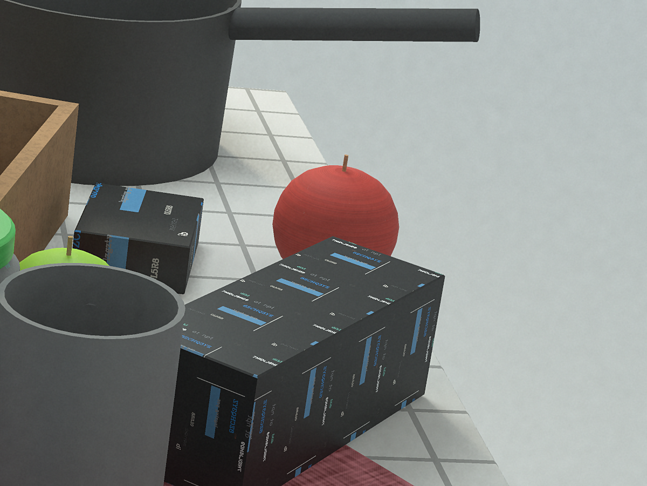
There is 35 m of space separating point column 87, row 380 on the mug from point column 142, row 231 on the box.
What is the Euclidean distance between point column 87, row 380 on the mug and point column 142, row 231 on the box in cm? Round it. 35 m can't be right. It looks like about 35 cm.
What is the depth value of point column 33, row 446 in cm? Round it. Maybe 83 cm.
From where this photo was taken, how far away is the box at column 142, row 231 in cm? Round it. Around 117 cm.
